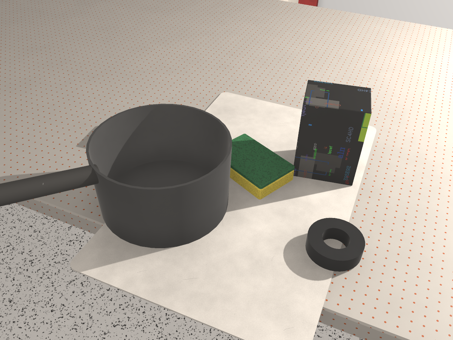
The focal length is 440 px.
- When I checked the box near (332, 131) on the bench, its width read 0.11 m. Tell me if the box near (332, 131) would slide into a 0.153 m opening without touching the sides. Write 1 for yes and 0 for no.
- 1
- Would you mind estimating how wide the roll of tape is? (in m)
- 0.085 m wide.
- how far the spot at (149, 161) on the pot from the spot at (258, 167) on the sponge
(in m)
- I get 0.211 m.
